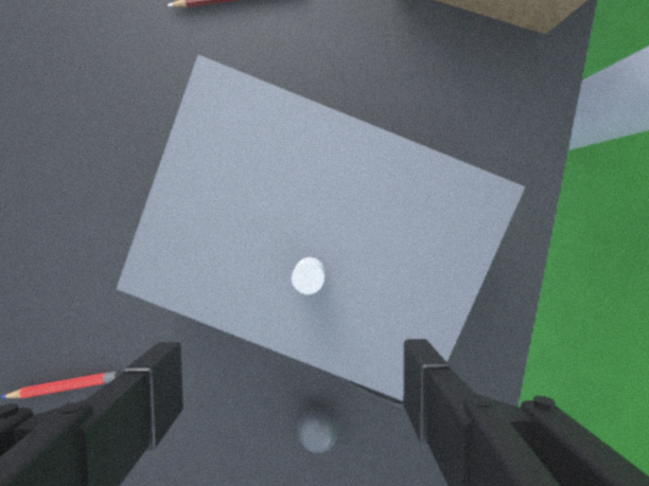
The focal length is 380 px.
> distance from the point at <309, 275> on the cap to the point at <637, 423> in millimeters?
Approximately 634 millimetres.
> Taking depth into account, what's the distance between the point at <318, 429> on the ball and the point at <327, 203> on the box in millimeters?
Approximately 212 millimetres.
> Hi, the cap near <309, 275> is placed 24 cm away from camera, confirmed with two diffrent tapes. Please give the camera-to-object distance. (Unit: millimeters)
240 millimetres.
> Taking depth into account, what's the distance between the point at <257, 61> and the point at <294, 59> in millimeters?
Approximately 34 millimetres.
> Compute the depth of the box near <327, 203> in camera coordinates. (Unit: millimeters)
Approximately 260 millimetres.
